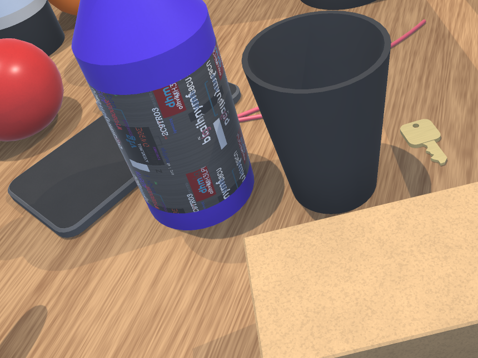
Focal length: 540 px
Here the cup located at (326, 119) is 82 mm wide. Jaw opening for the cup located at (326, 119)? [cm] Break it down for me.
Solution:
Real size = 8.2 cm (as stated)
There's nothing to calculate: the width is 8.2 cm.
